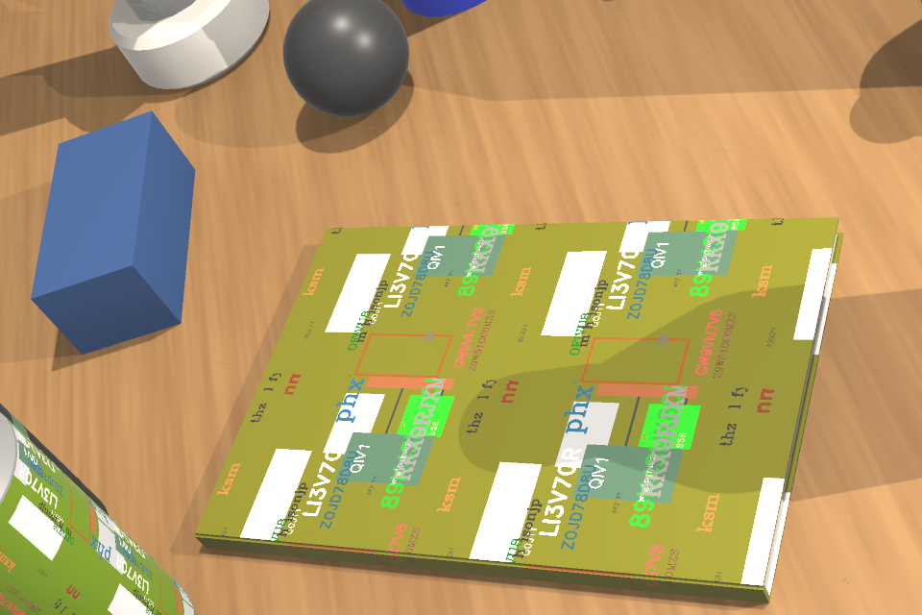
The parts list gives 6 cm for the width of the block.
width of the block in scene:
6 cm.
